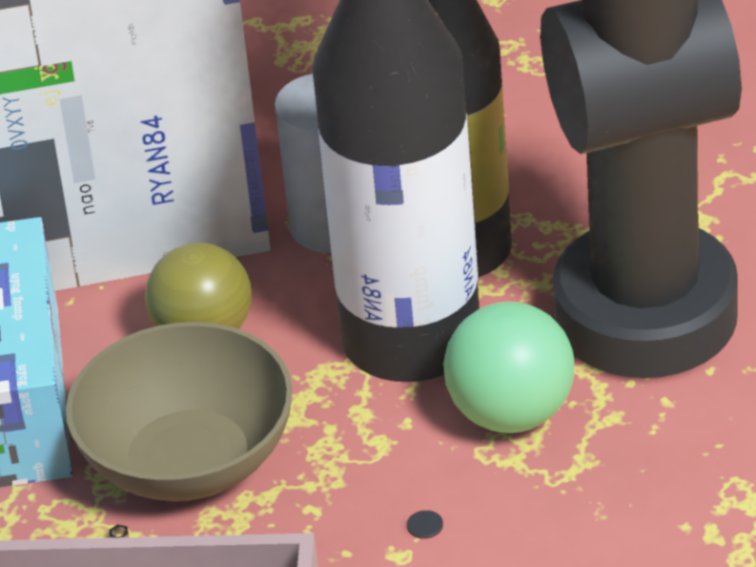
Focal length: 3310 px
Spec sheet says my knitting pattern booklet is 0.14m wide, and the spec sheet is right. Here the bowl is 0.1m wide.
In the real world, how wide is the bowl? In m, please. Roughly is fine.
0.1m.
